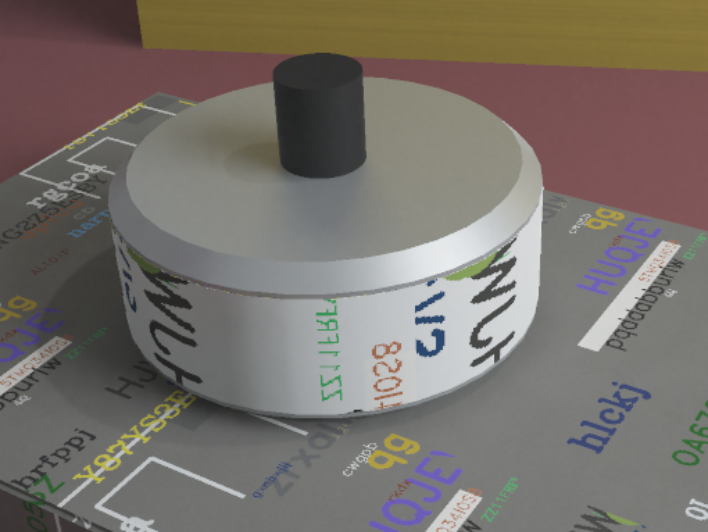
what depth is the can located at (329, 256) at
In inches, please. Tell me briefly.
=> About 8.7 inches.
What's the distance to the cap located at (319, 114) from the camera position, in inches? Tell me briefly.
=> About 9.4 inches from the camera.
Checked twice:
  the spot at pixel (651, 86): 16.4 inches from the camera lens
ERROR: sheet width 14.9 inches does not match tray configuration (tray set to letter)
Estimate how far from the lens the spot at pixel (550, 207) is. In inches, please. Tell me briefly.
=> Depth: 11.9 inches.
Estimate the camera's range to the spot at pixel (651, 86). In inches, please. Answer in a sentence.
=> The depth is 16.4 inches.
